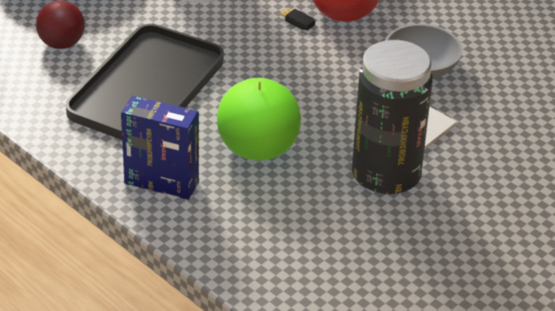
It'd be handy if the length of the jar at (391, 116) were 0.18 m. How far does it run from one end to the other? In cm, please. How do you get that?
Distance from the camera ≈ 137.3 cm
Edges: (385, 193), (399, 40)
Size in the image = √((399 - 385)² + (193 - 40)²) = 154 px
Focal length ≈ 1440 px
Physical size = distance from the camera × size in the image / focal length = 137.3 × 154 / 1440 = 14.7 cm
